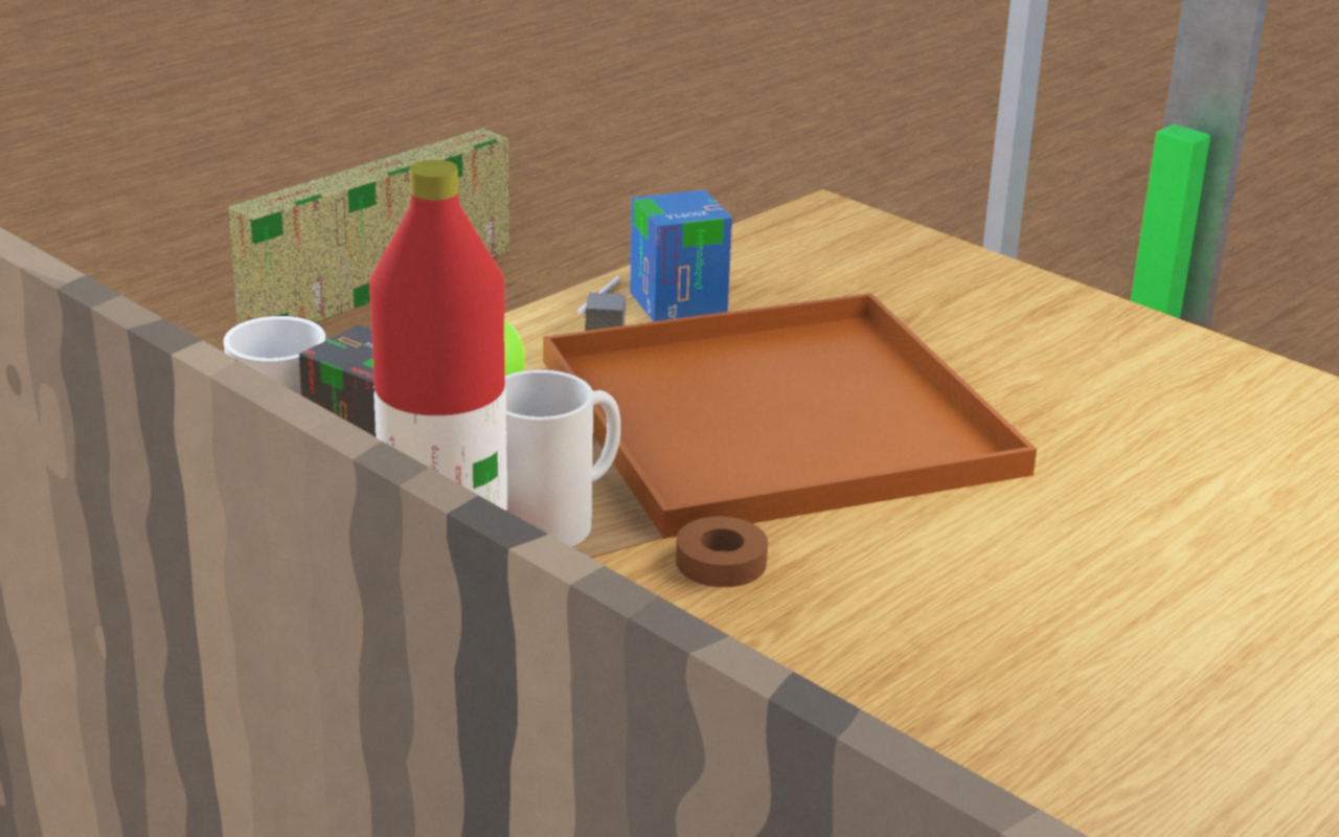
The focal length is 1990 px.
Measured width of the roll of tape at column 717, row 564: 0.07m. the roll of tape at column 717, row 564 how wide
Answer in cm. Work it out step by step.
Actual span = 7.0 cm (given)
There's nothing to calculate: the width is 7.0 cm.
